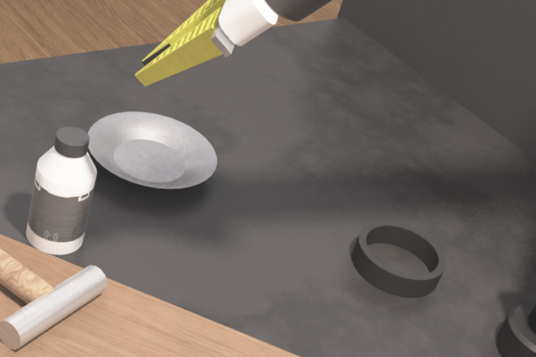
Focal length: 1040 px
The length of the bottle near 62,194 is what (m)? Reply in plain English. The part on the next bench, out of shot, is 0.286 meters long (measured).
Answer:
Looks like 0.123 meters.
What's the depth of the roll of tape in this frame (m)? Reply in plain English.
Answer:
Roughly 1.013 meters.
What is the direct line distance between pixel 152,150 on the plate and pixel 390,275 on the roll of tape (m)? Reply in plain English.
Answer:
Around 0.292 meters.
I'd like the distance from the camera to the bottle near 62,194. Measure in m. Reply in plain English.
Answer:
It's roughly 0.923 meters from the lens.
